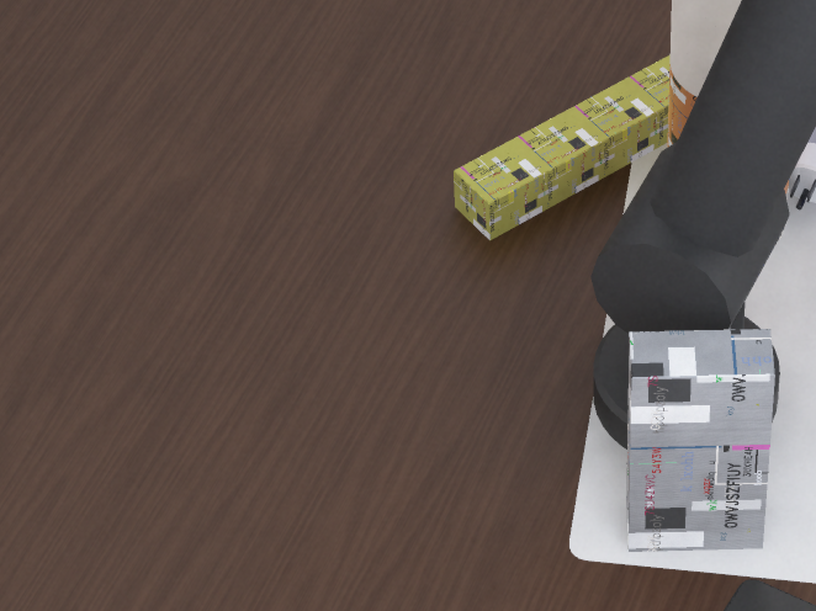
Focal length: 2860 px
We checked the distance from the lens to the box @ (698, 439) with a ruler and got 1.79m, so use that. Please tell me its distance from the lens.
1.79m
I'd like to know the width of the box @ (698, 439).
0.09m
